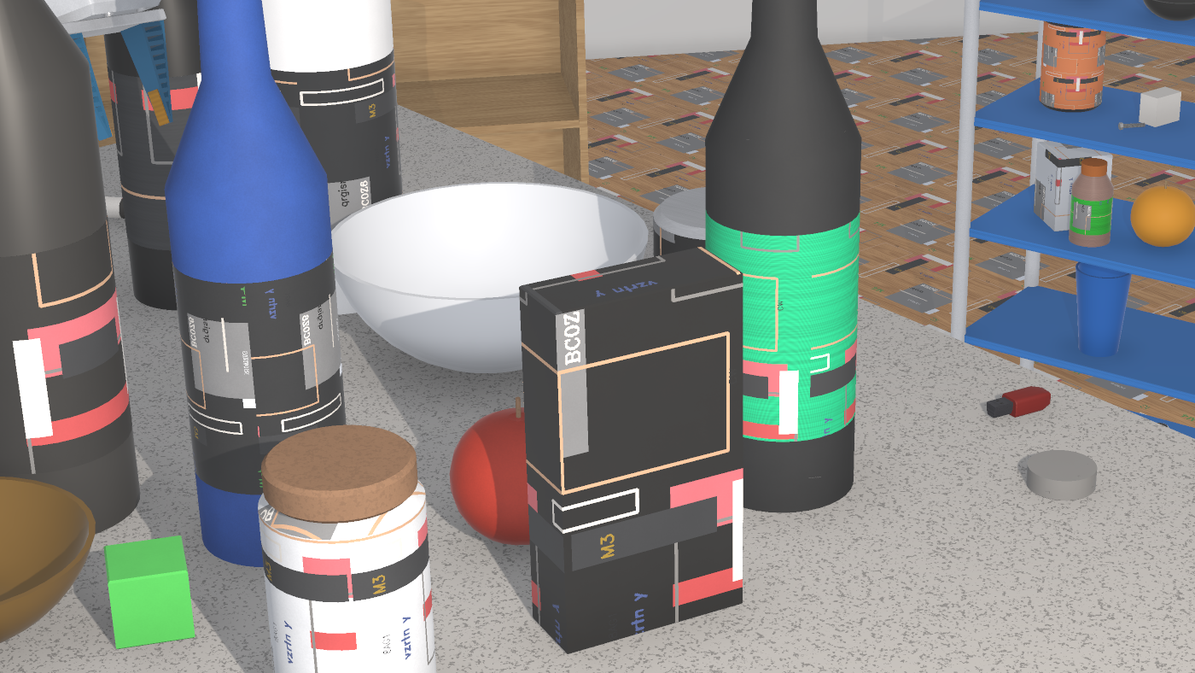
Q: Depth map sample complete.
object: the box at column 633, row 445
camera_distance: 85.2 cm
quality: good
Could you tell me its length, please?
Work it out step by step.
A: Depth ≈ 85.2 cm, as given
Endpoints: (630, 262), (645, 631)
Size in the image = sqrt((645 - 630)^2 + (631 - 262)^2) = 369 px
Focal length ≈ 2270 px
True size = depth * size in the image / focal length = 85.2 * 369 / 2270 = 13.8 cm
